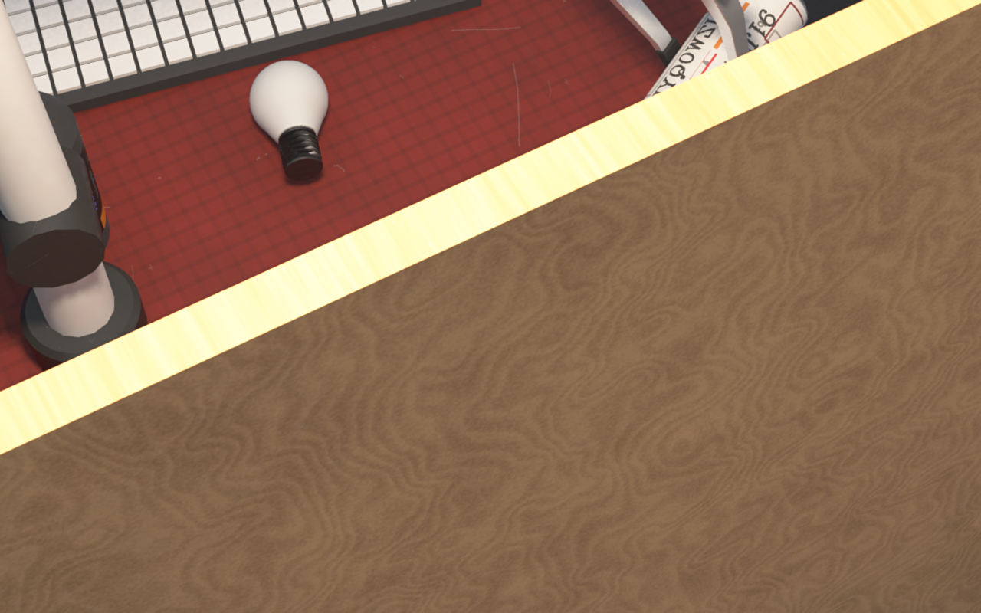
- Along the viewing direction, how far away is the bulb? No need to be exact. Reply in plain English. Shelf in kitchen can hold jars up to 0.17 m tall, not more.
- The distance between the lens and the bulb is 1.4 m.
